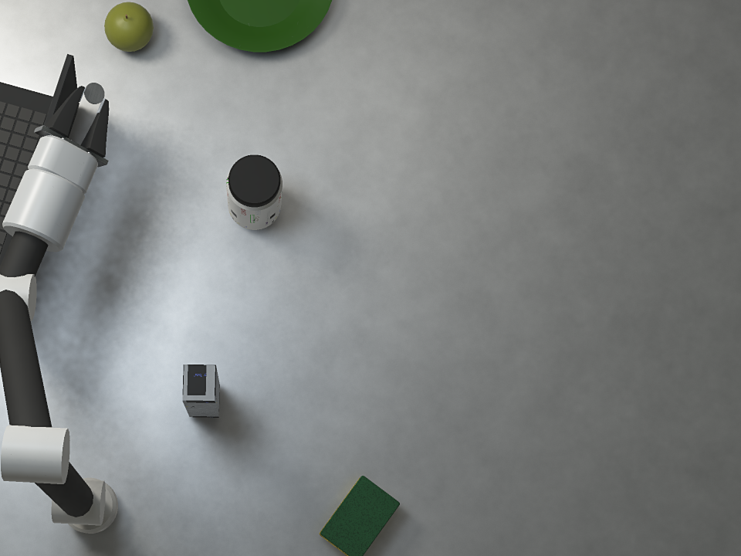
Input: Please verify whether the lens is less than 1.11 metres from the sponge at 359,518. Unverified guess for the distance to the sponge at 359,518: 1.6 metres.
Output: no
